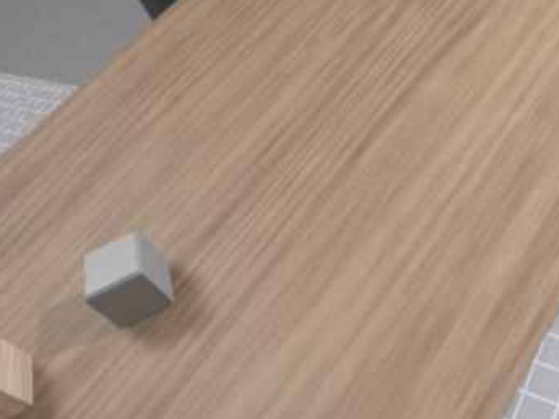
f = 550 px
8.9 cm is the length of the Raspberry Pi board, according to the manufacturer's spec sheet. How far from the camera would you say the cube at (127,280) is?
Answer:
25.4 cm
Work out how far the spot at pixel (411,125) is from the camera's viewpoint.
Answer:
28.4 cm
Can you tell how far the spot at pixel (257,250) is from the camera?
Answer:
27.2 cm
